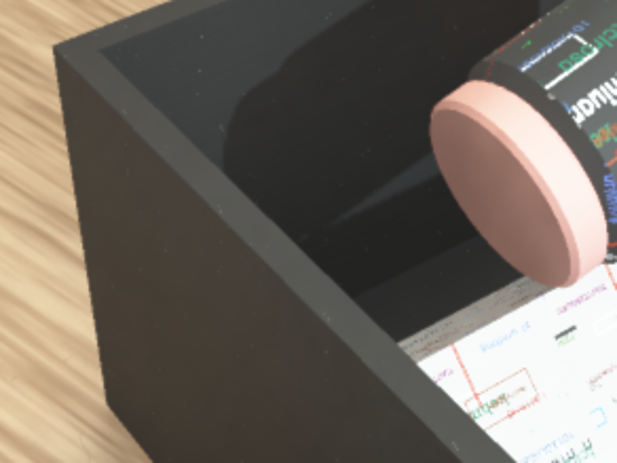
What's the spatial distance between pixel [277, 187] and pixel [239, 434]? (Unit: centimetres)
approximately 11.8 centimetres
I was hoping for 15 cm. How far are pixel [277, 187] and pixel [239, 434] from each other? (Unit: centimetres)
approximately 11.8 centimetres
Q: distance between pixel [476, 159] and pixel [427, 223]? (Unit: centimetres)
approximately 15 centimetres
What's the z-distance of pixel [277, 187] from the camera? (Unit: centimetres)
approximately 55.7 centimetres
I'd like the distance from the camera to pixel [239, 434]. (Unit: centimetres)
approximately 47.1 centimetres
